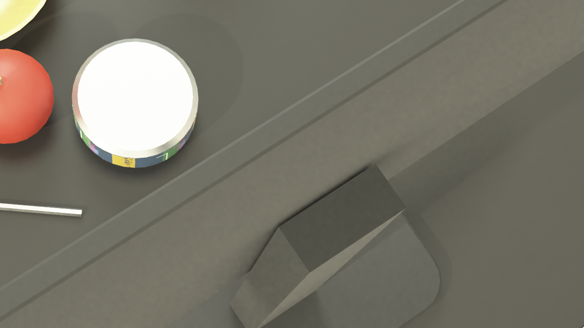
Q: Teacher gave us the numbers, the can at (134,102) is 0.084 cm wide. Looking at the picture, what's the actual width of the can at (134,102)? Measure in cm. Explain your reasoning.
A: 0.084 cm can't be right, so I'll go by the picture.
Distance ≈ 79.1 cm
Opposite edges: (72, 107), (198, 98)
Span in the image = sqrt((198 - 72)^2 + (107 - 98)^2) = 126 px
Focal length ≈ 1170 px
Physical span = distance * span in the image / focal length = 79.1 * 126 / 1170 = 8.5 cm
